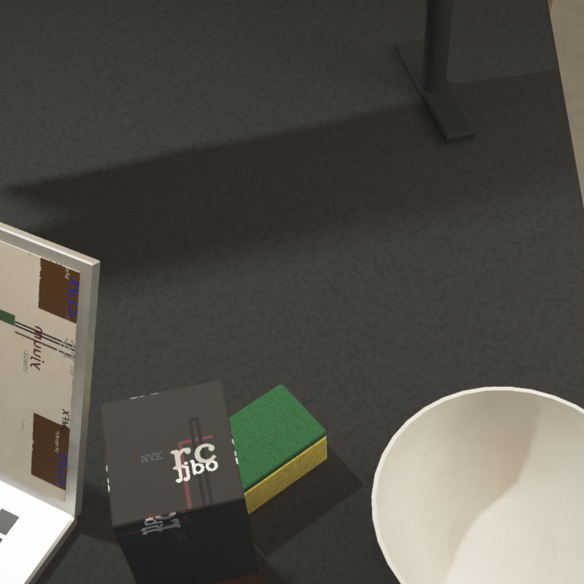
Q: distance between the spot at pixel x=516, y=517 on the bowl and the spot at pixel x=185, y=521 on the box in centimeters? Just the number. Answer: 29.9
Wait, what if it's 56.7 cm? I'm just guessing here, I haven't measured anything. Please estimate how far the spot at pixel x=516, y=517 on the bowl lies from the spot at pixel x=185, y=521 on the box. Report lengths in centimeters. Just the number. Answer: 29.9
